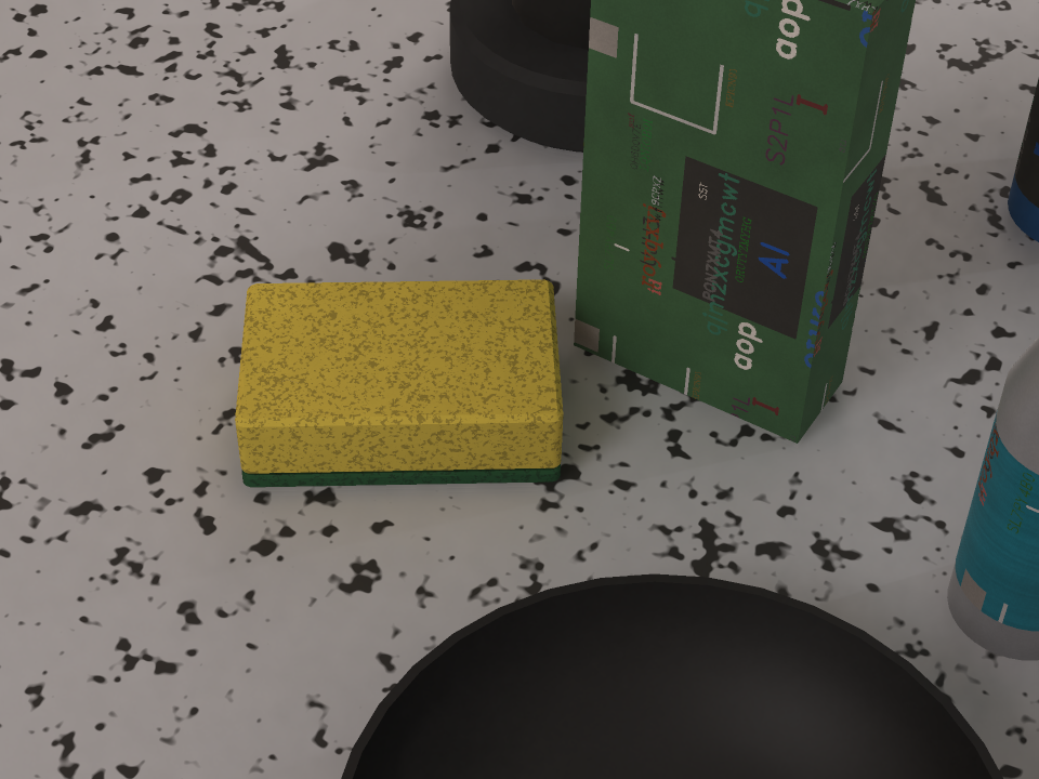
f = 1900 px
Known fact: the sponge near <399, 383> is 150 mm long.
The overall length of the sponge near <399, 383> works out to 150 mm.
